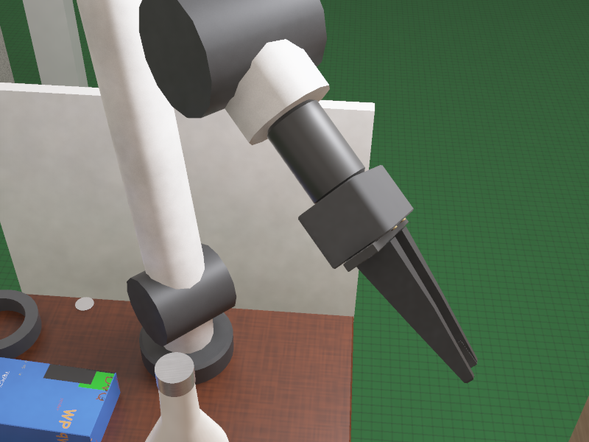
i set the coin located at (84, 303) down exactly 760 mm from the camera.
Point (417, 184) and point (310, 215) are 1551 mm apart.
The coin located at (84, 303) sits 760 mm from the camera.
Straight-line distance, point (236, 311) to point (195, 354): 87 mm.
